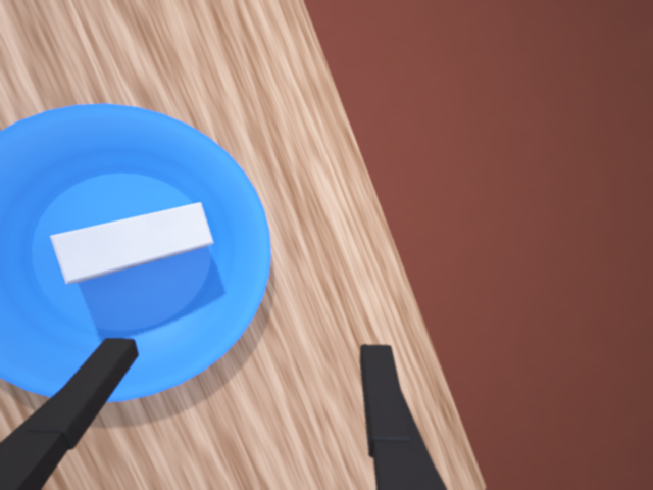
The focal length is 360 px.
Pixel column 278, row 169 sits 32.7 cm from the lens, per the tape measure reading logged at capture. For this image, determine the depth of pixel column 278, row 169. It's 32.7 cm away.
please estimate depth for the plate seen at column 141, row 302 That's 26.5 cm.
